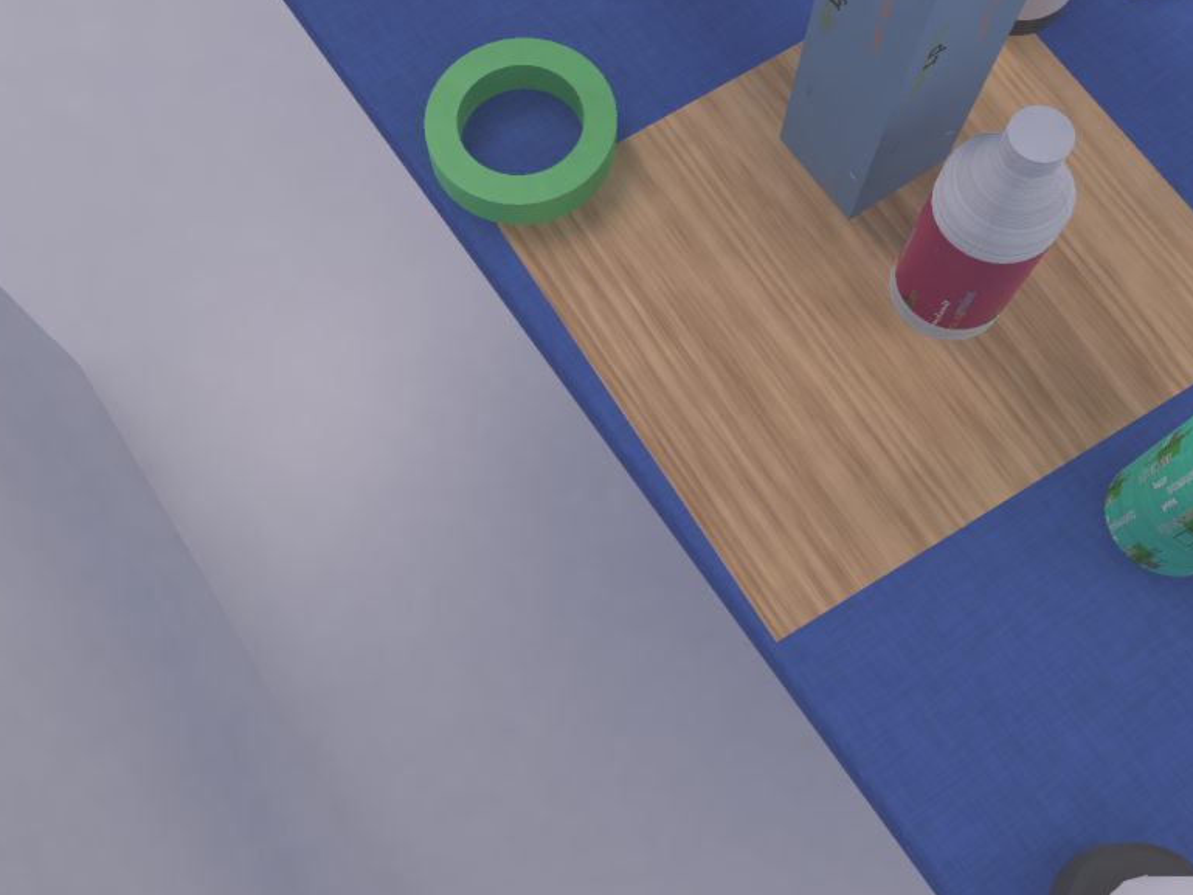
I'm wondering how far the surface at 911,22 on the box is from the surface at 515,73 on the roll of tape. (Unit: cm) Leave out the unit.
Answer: 26.3
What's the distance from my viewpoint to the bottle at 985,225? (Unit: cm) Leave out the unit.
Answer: 59.4
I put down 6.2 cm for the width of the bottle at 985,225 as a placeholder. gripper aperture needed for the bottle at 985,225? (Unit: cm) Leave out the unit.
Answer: 6.3
